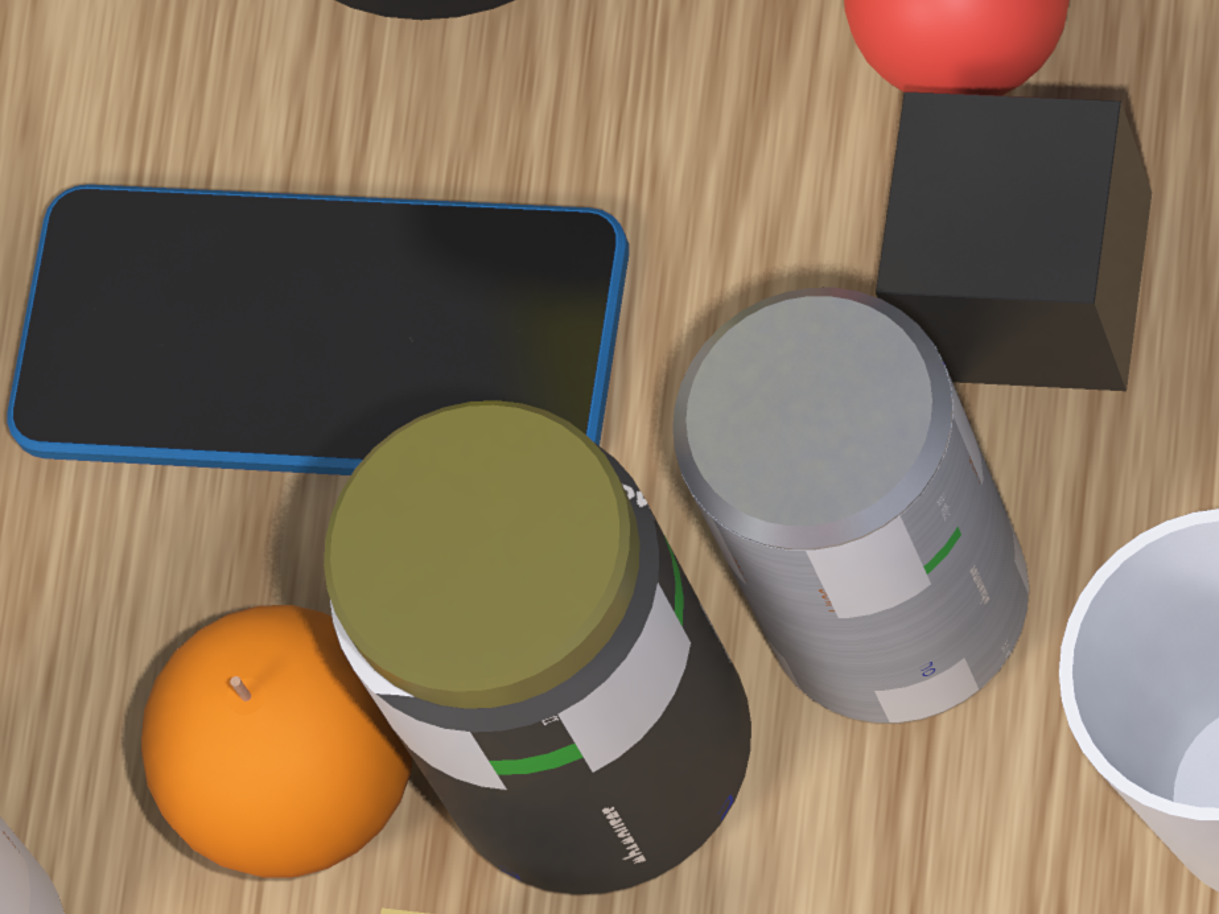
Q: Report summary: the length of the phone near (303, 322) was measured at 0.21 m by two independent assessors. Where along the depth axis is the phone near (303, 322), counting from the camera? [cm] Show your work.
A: Actual size = 21.0 cm (given)
Endpoints: (25, 320), (614, 348)
Size in the image = √((614 − 25)² + (348 − 320)²) = 590 px
Focal length ≈ 7340 px
Distance = focal length × actual size ÷ size in the image = 7340 × 21.0 ÷ 590 = 261.3 cm
